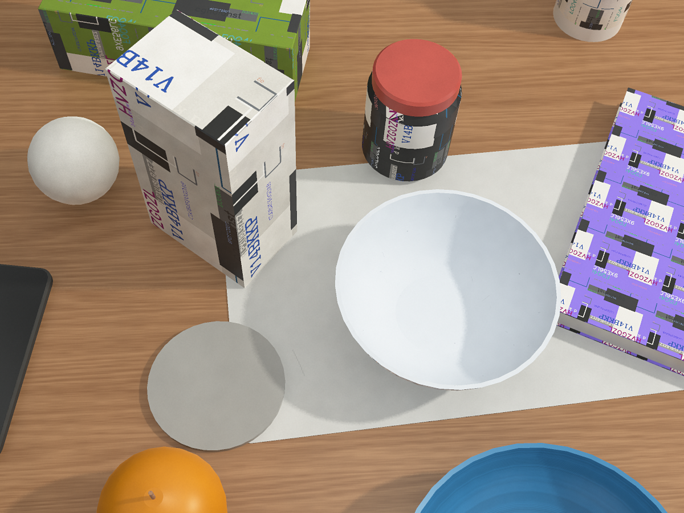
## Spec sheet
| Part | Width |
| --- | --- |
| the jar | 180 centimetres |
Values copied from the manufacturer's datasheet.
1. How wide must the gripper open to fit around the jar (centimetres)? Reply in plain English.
About 6.9 centimetres, going by the photo. Is 180 centimetres a typo?
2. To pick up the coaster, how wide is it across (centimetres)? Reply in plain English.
Around 9.5 centimetres, I'd say.
